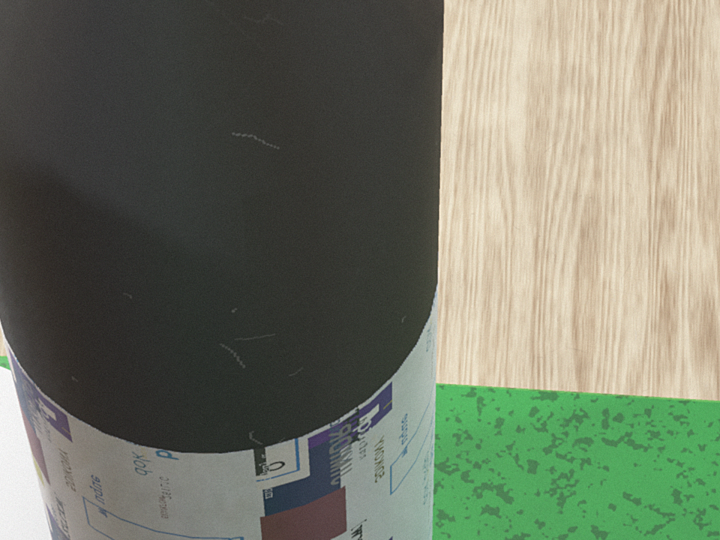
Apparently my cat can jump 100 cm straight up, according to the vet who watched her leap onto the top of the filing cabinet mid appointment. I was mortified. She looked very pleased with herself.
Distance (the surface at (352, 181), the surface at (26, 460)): 25.5 cm
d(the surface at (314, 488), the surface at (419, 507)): 5.6 cm
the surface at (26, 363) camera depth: 45.2 cm
